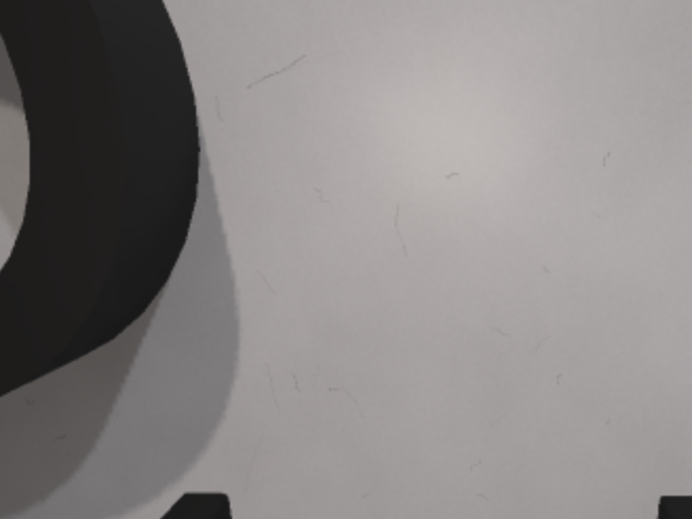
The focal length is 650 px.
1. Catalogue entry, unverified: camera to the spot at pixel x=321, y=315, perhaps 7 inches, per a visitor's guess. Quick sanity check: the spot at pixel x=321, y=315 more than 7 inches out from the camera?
no
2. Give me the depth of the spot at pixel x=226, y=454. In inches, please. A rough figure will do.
6 inches
